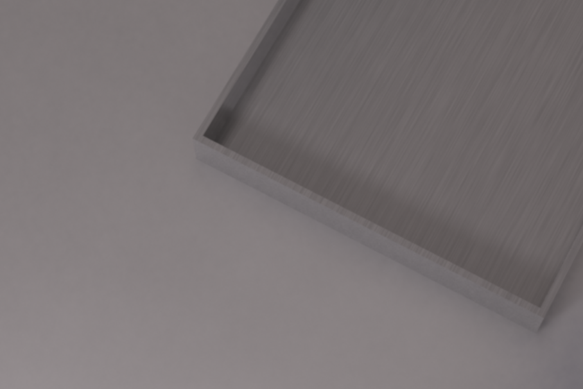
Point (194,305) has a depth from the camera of 81.4 centimetres.
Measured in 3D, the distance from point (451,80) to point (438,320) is 13.9 centimetres.
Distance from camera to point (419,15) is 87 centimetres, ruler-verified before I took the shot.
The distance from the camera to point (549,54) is 86.1 centimetres.
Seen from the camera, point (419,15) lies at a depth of 87 centimetres.
